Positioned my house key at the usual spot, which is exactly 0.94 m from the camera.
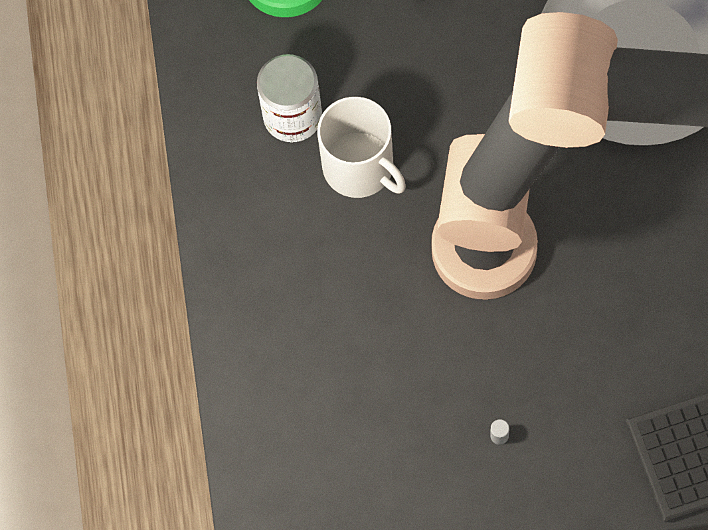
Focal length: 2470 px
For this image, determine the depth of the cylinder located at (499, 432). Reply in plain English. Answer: The camera sees the cylinder located at (499, 432) at a depth of 2.92 m.
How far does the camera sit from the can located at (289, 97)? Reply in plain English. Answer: In camera coordinates, the can located at (289, 97) has a depth of 2.99 m.
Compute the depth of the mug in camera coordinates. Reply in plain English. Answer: In camera coordinates, the mug has a depth of 3.08 m.
